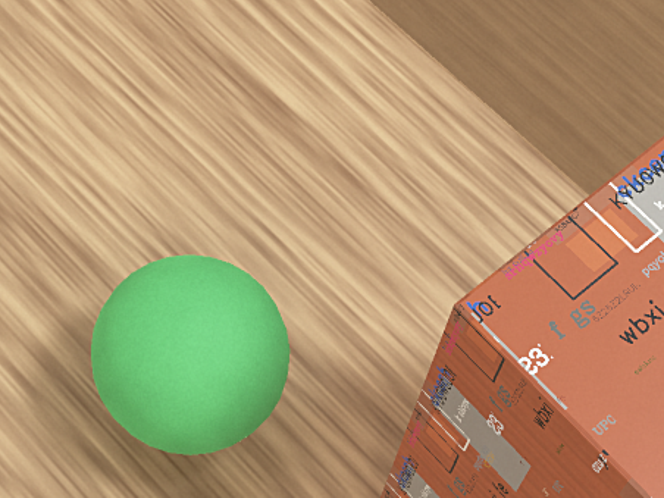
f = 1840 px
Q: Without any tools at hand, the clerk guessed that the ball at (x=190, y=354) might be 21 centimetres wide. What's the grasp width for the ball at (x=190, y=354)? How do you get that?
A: Depth ≈ 51.5 cm
Endpoints: (91, 354), (288, 354)
Span in the image = 288 − 91 = 197 px
True span = depth × span in the image ÷ focal length = 51.5 × 197 ÷ 1840 = 5.5 cm
